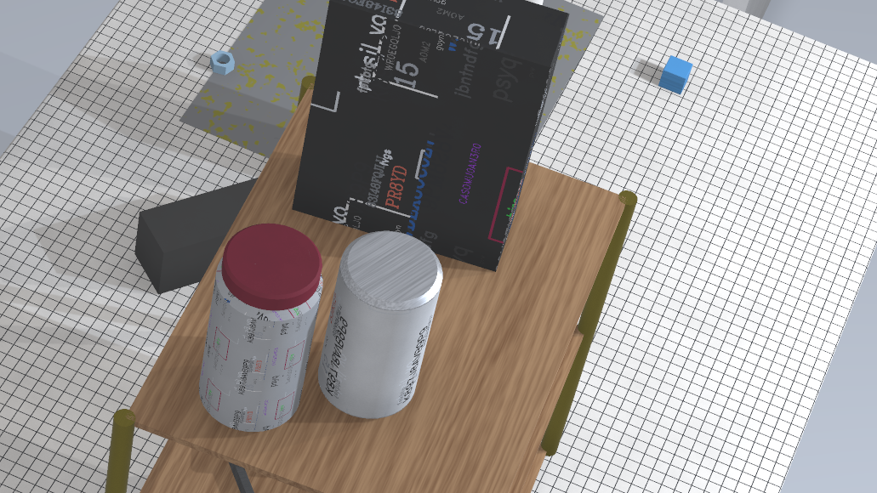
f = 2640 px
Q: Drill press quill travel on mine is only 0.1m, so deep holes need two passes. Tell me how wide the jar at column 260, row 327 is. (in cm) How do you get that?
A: Distance: about 166.3 cm
Endpoints: (210, 317), (312, 337)
Size in pixels = sqrt((312 - 210)^2 + (337 - 317)^2) = 104 px
True size = distance * size in pixels / focal length = 166.3 * 104 / 2640 = 6.6 cm
